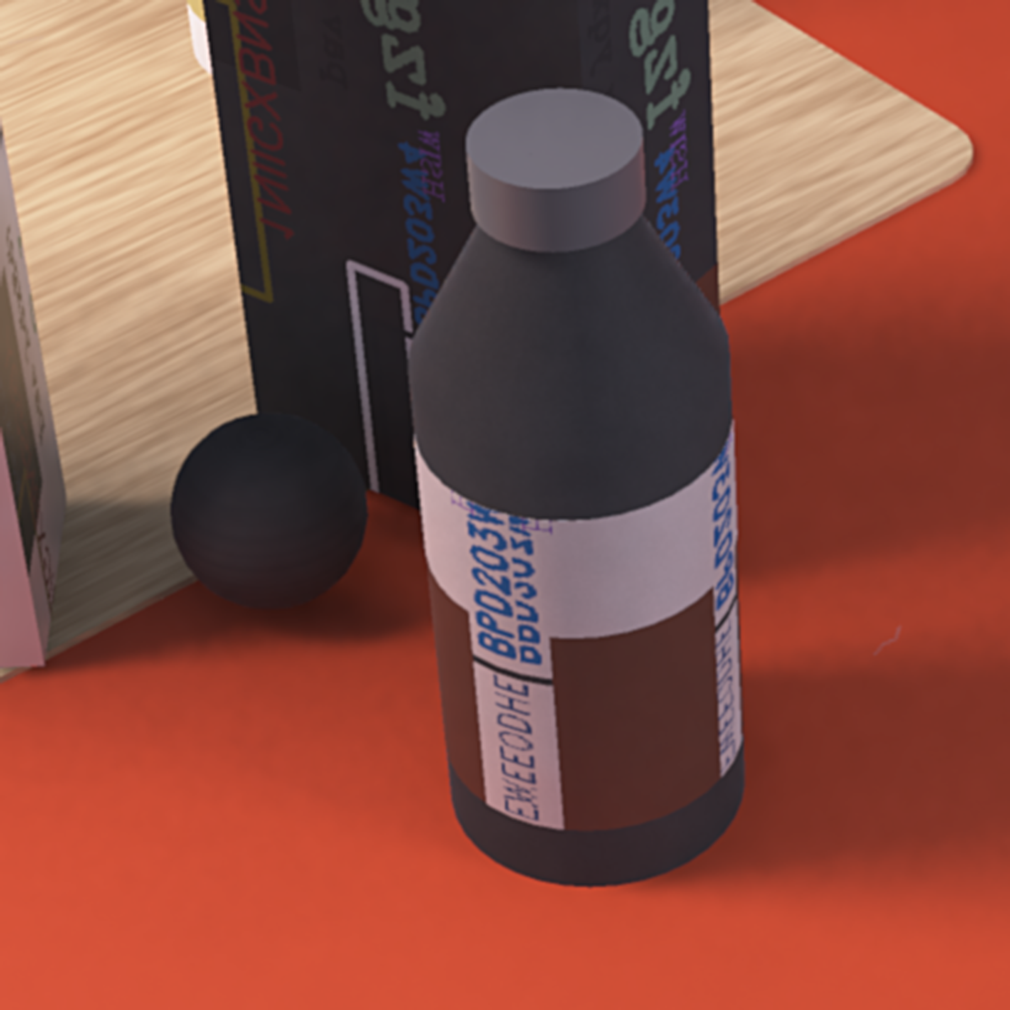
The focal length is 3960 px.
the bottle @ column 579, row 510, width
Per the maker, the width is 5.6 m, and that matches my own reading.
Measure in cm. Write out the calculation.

5.6 m can't be right, so I'll go by the picture.
Distance: about 70.6 cm
Edges: (422, 495), (735, 480)
Apparent size = sqrt((735 - 422)^2 + (495 - 480)^2) = 313 px
True size = distance * apparent size / focal length = 70.6 * 313 / 3960 = 5.6 cm
